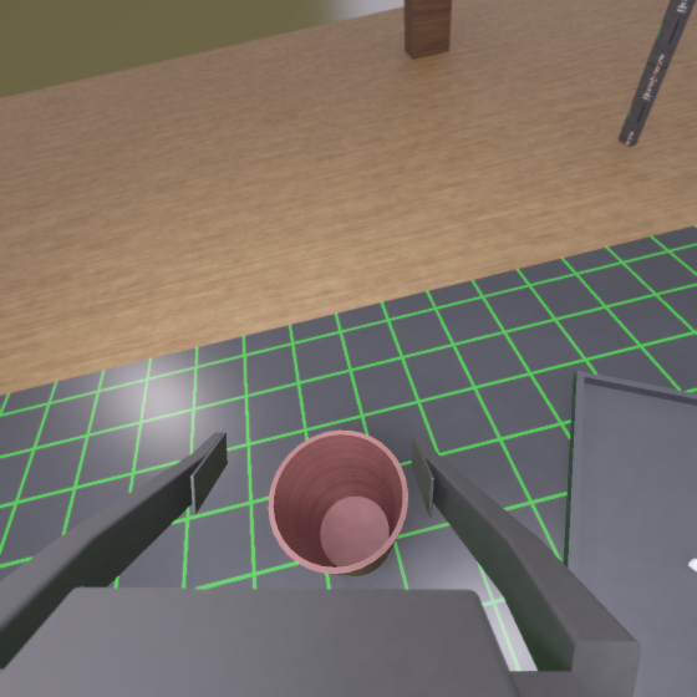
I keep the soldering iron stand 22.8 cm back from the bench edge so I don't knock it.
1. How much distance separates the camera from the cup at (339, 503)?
31.1 cm
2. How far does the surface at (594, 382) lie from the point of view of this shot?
34.3 cm
